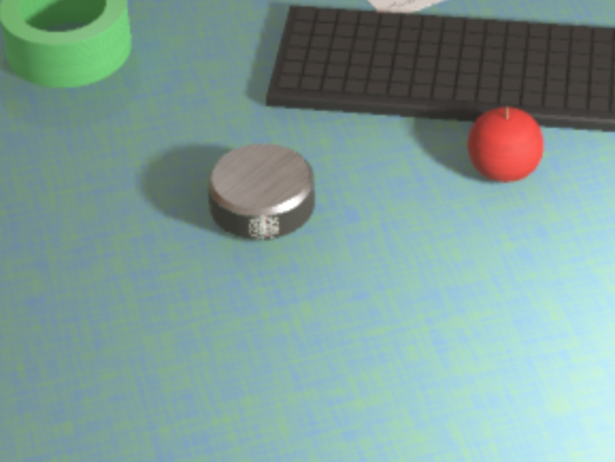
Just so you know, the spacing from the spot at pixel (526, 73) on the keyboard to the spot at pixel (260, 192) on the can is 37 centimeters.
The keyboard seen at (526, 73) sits 216 centimeters from the camera.
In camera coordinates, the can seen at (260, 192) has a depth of 200 centimeters.
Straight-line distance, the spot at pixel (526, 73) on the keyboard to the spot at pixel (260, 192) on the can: 37 centimeters.
